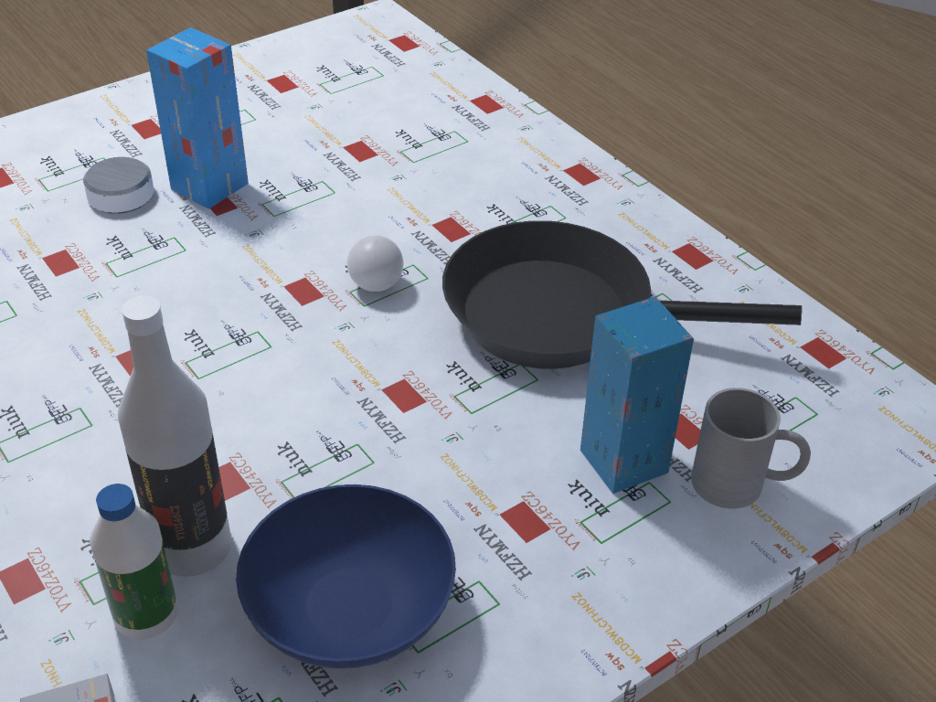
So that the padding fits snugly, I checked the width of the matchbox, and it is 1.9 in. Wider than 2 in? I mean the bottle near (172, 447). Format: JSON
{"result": true}
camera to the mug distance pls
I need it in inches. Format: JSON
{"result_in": 46.8}
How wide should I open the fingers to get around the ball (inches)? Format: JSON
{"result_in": 2.5}
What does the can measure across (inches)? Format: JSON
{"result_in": 3.3}
